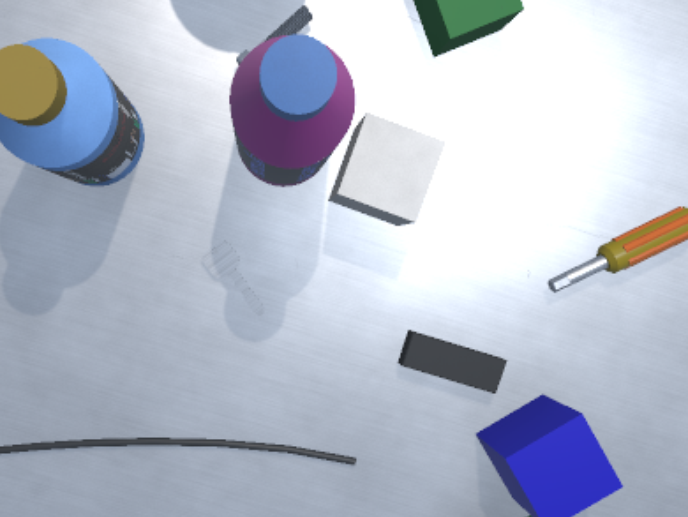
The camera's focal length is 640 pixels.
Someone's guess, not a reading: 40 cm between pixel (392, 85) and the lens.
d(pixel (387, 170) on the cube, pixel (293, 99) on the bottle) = 10.8 cm.
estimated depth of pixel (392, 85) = 39.8 cm.
